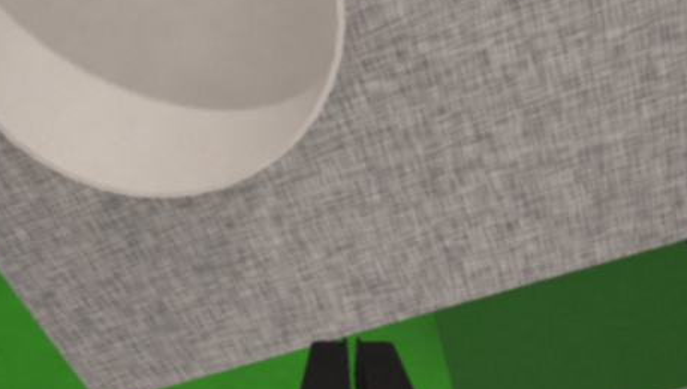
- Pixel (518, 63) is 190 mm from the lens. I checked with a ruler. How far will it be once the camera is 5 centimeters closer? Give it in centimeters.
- 14 centimeters
